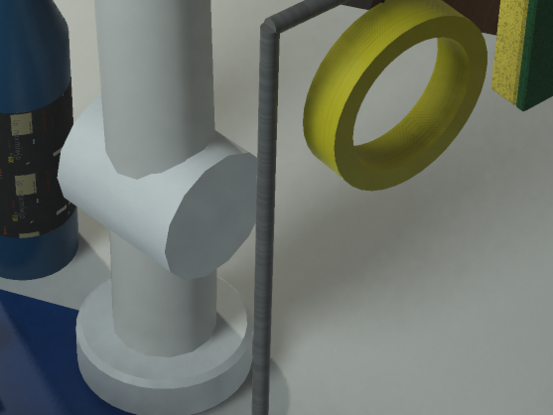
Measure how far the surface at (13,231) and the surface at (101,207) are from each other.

Roughly 0.17 metres.

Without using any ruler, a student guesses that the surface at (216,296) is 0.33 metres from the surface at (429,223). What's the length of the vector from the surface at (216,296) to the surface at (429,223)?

Around 0.19 metres, point to point.

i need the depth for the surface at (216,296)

It's roughly 1.54 metres from the lens.

